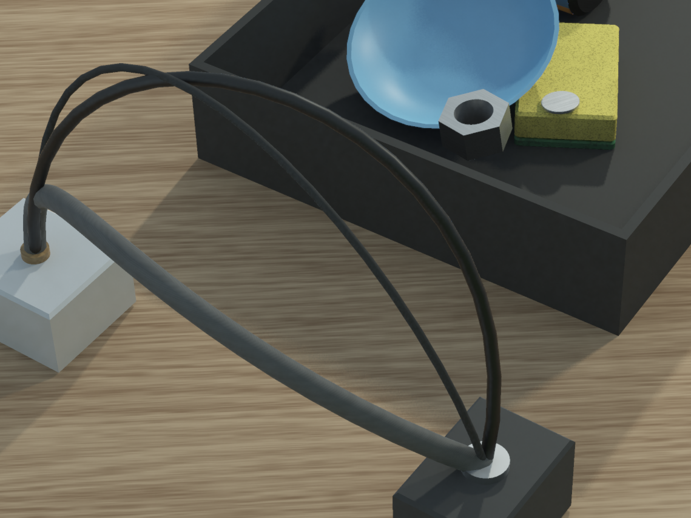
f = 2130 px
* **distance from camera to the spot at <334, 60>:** 1.41m
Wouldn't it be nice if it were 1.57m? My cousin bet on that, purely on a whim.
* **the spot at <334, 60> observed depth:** 1.41m
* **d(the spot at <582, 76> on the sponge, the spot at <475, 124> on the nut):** 0.11m
